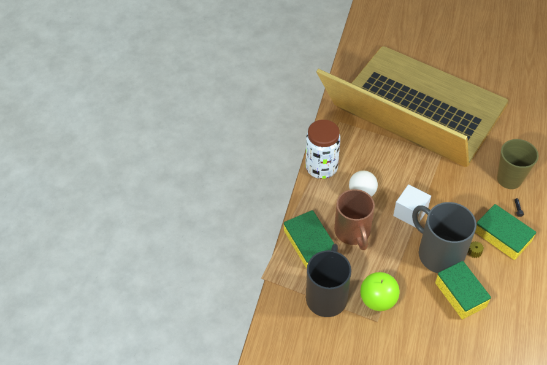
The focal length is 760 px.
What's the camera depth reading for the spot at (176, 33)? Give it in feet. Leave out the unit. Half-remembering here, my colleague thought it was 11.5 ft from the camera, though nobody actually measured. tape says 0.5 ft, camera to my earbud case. 8.9
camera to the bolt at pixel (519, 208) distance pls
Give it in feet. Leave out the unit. 4.9
